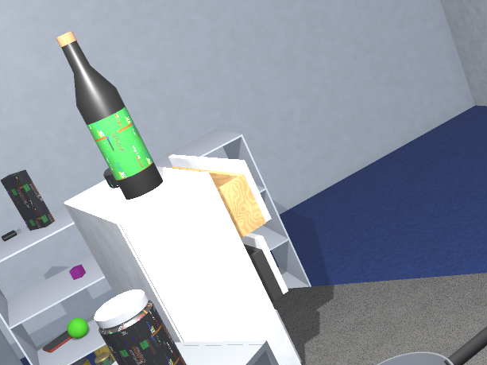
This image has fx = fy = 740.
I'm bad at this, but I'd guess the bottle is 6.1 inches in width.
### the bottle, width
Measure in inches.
about 2.9 inches

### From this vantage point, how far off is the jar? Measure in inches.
about 37.2 inches

